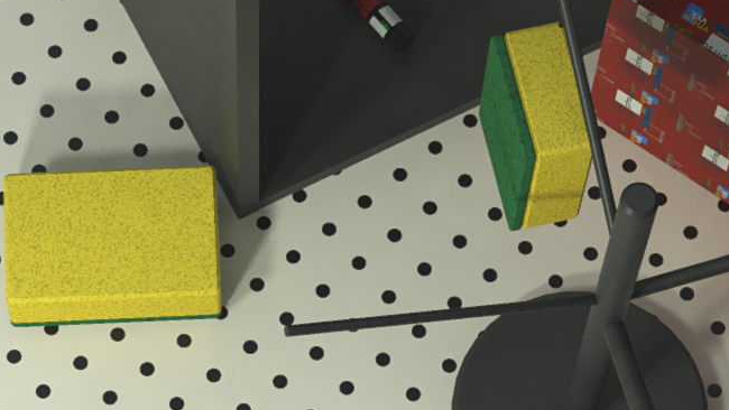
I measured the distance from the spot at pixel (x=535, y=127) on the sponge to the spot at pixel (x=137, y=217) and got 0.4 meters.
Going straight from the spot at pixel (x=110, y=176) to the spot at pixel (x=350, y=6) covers 0.2 meters.
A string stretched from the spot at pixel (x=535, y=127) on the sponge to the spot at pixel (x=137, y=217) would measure 0.4 meters.
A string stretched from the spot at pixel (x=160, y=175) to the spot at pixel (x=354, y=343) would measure 0.2 meters.
